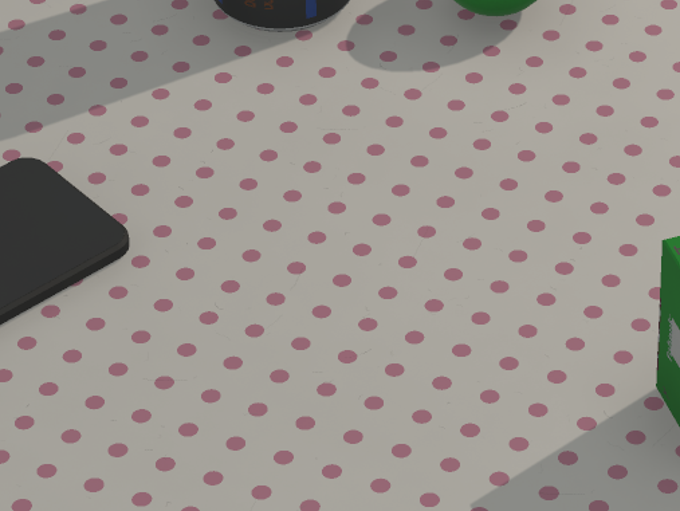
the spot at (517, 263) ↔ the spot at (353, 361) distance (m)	0.1
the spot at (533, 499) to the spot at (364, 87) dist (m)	0.3
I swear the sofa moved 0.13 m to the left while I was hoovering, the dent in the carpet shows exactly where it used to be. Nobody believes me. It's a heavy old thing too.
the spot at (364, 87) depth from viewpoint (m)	1.5
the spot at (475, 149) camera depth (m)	1.5
